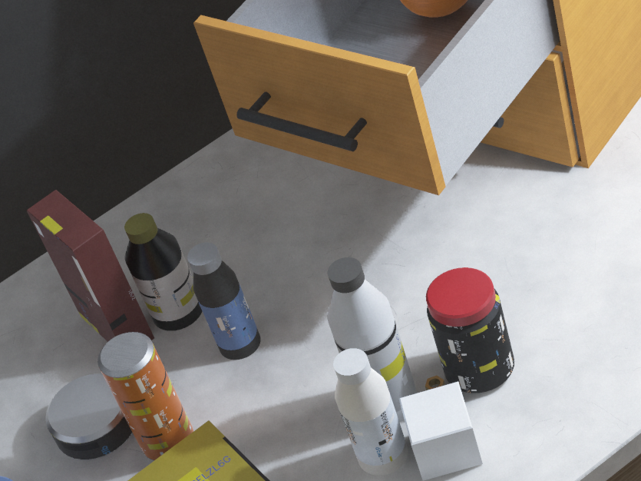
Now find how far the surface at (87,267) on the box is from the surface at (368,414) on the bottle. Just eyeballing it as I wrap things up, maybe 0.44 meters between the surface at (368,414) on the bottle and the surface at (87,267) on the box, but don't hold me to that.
0.33 meters
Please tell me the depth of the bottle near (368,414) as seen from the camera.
1.4 meters
